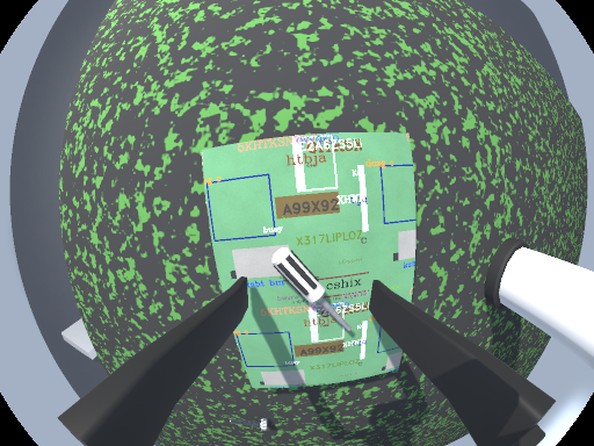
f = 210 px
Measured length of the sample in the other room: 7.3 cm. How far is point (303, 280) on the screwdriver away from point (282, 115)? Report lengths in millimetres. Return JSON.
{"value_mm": 119}
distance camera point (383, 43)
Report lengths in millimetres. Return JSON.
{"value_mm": 136}
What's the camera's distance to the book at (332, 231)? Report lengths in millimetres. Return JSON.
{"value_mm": 134}
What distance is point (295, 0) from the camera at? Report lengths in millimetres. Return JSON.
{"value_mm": 127}
